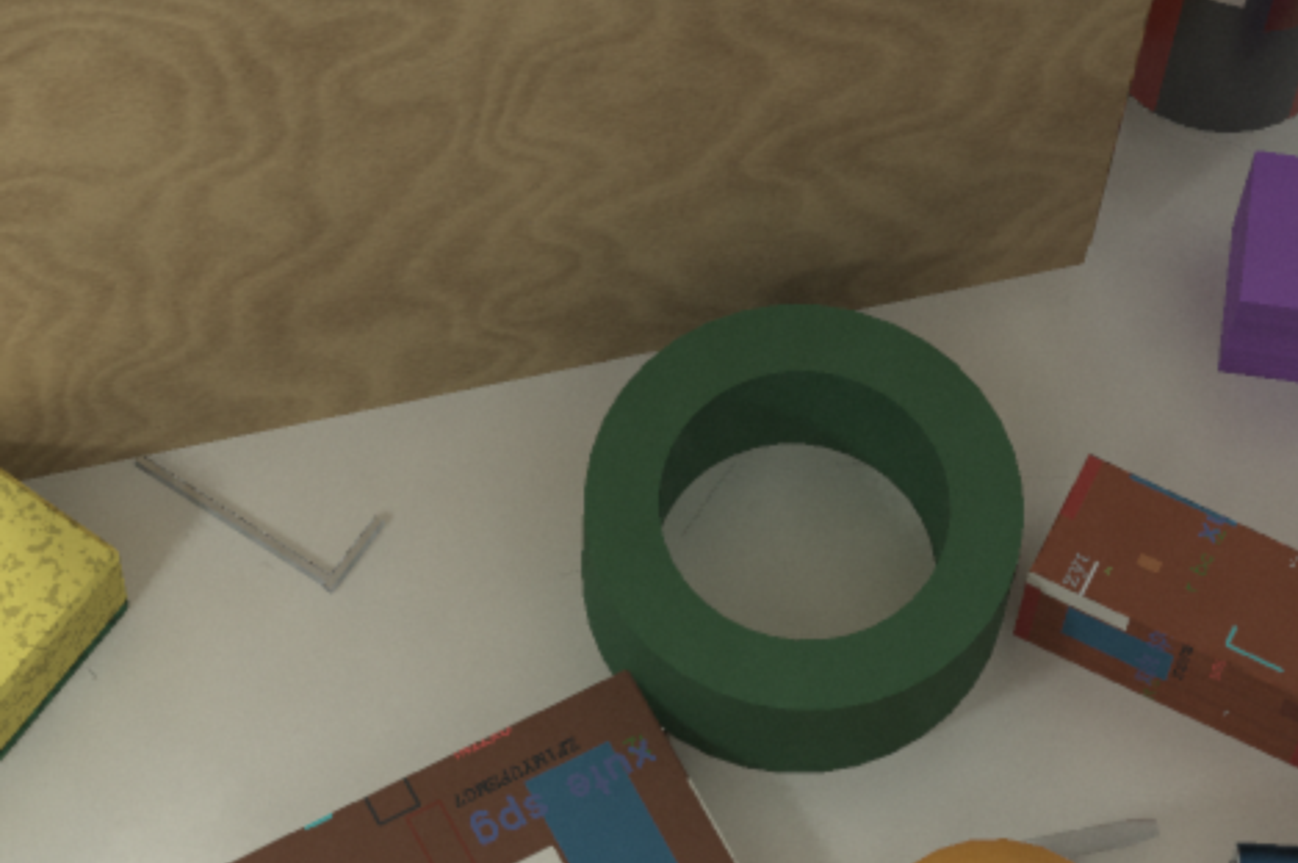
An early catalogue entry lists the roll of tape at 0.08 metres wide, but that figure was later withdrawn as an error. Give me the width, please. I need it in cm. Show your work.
Distance from the camera ≈ 129.0 cm
Edges: (582, 539), (1019, 539)
Size in the image = 1019 − 582 = 437 px
Focal length ≈ 4990 px
Actual size = distance from the camera × size in the image ÷ focal length = 129.0 × 437 ÷ 4990 = 11.3 cm
